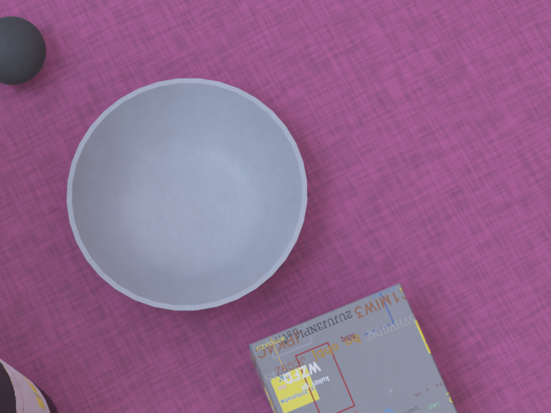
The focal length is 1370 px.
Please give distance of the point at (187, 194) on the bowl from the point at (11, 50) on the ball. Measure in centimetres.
13.8 centimeters
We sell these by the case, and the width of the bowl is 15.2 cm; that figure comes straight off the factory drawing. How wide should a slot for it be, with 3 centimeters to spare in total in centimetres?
18.2 centimeters
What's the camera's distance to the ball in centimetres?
89.6 centimeters
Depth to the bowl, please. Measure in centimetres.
91.2 centimeters
